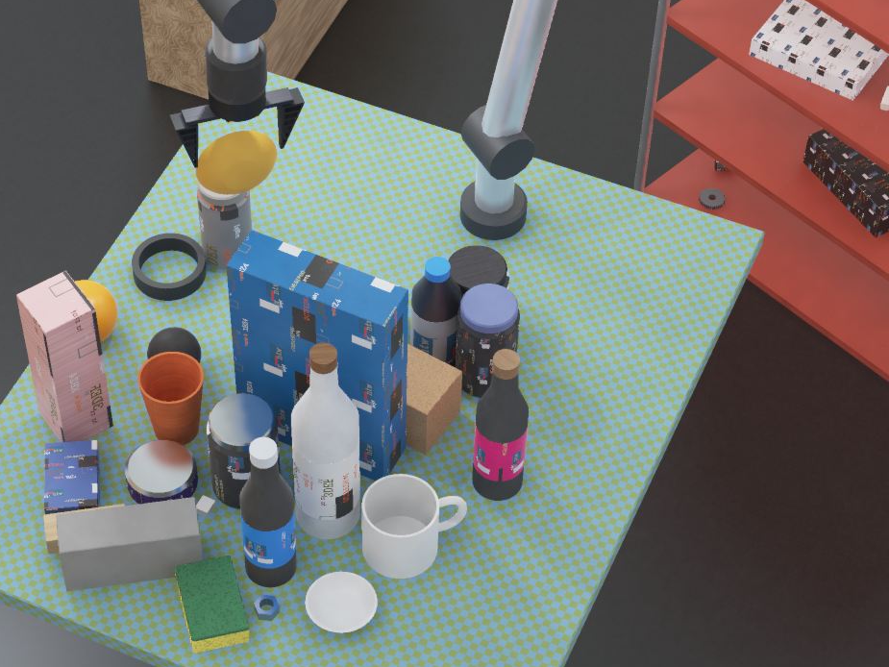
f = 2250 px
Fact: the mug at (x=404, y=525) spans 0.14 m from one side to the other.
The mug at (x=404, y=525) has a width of 0.14 m.
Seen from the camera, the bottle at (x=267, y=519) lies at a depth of 3.46 m.
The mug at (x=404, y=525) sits 3.68 m from the camera.
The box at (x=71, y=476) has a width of 0.09 m.
